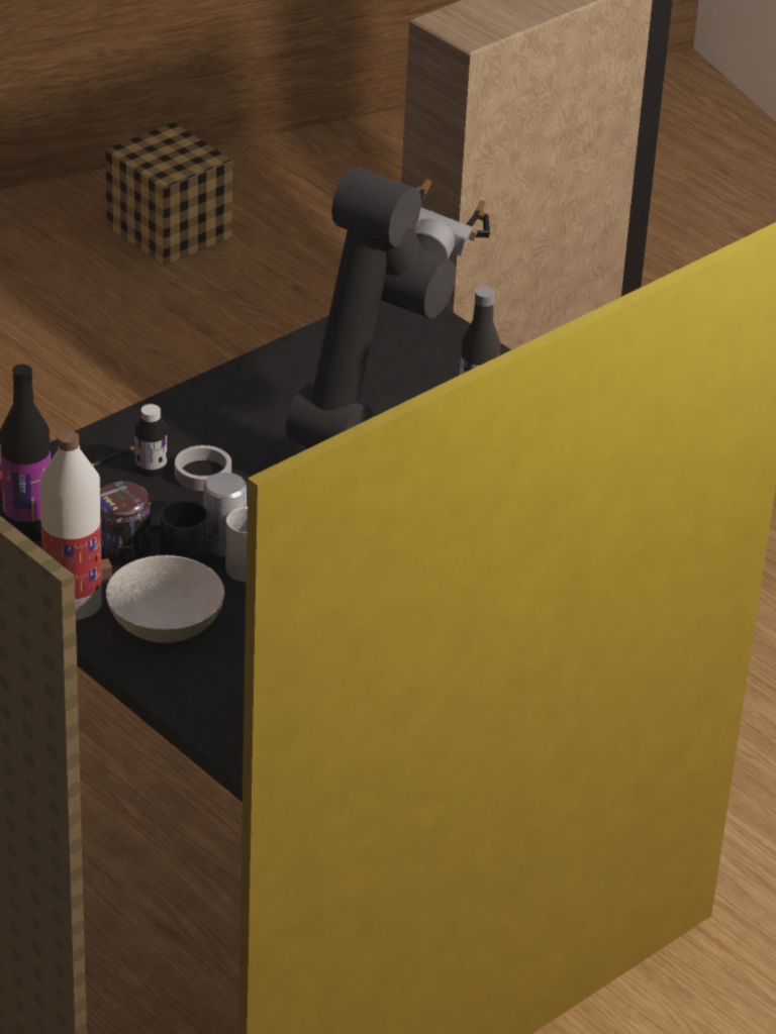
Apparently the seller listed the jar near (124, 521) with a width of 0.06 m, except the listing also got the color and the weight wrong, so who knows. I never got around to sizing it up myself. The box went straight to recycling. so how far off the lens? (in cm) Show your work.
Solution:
Real span ≈ 7.6 cm
Edge pixels: (100, 521), (150, 521)
Span in pixels = 150 - 100 = 50 px
Focal length ≈ 3040 px
Distance = focal length · real span / span in pixels = 3040 · 7.6 / 50 = 462.1 cm
